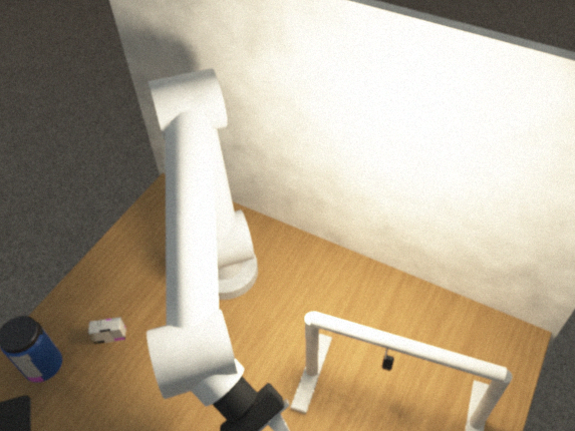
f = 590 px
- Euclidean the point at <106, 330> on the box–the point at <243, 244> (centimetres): 31
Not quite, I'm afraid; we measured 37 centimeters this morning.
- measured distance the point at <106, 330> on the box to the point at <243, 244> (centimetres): 37
